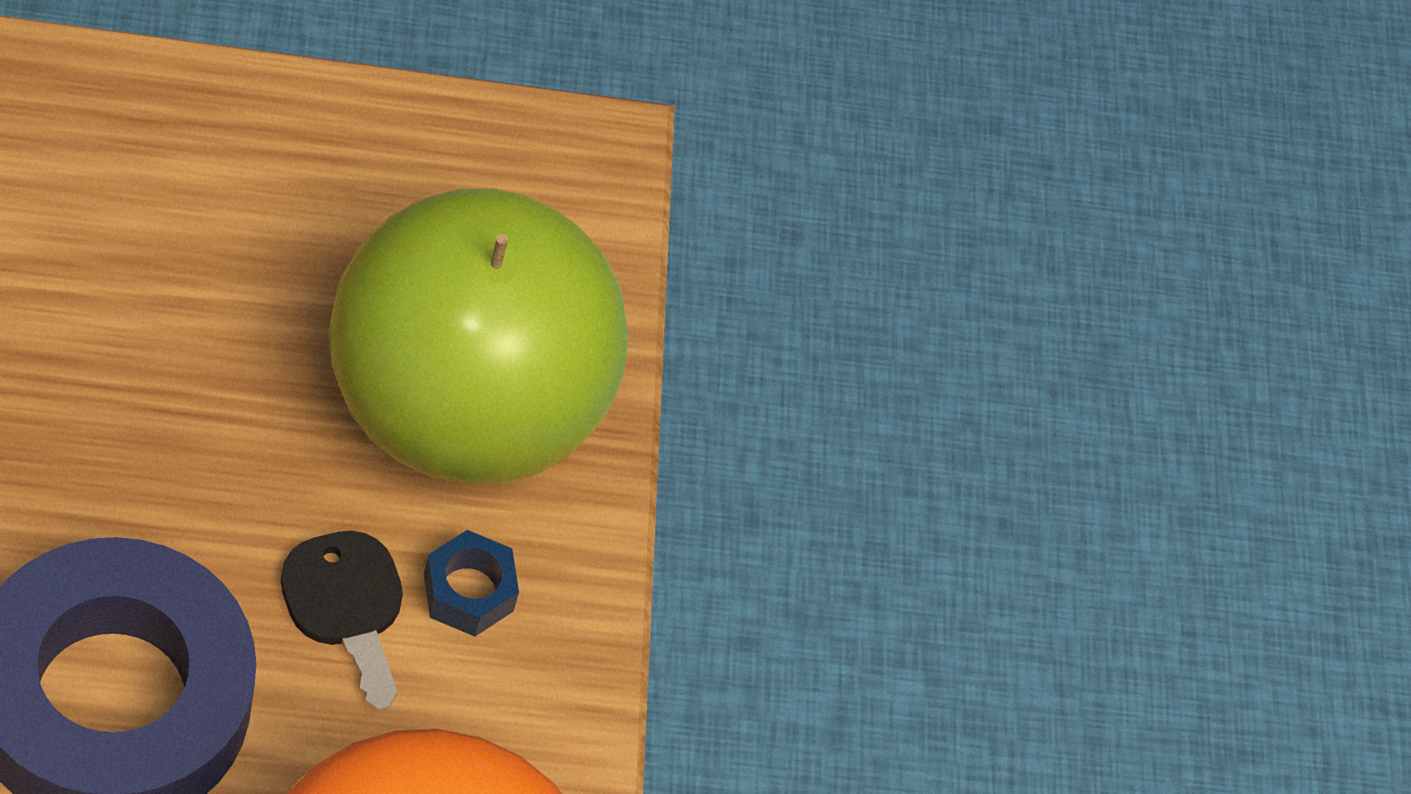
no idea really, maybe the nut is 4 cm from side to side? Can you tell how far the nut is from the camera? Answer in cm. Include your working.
True size ≈ 2.2 cm
Endpoints: (425, 564), (515, 601)
Size in the image = sqrt((515 - 425)^2 + (601 - 564)^2) = 97 px
Focal length ≈ 3240 px
Distance from the camera = focal length * true size / size in the image = 3240 * 2.2 / 97 = 73.5 cm
